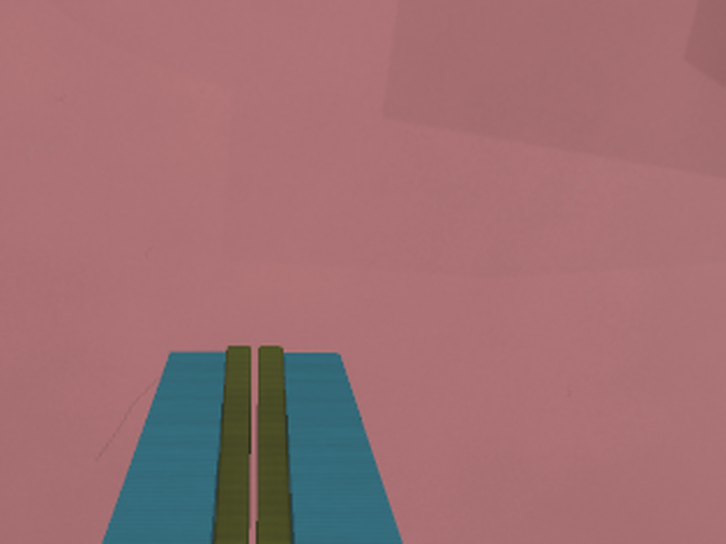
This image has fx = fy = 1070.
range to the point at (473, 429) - 175 millimeters.
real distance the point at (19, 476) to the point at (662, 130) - 112 millimeters.
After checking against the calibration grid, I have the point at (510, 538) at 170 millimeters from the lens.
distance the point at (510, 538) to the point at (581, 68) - 74 millimeters.
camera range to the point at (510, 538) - 170 millimeters.
